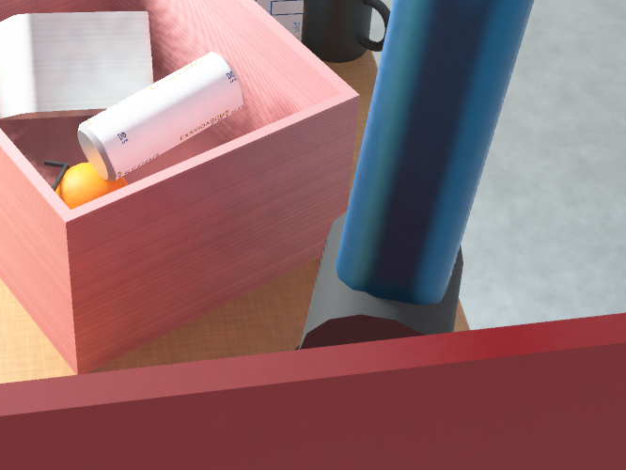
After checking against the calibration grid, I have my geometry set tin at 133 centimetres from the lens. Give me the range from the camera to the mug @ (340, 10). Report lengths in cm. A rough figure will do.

It's about 140 centimetres away.

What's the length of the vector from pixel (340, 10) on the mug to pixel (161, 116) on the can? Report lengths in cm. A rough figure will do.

roughly 29 centimetres

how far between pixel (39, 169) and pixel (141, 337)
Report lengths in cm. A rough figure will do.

About 22 centimetres, straight-line.

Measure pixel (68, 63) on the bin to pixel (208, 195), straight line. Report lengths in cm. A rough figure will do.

Around 20 centimetres.

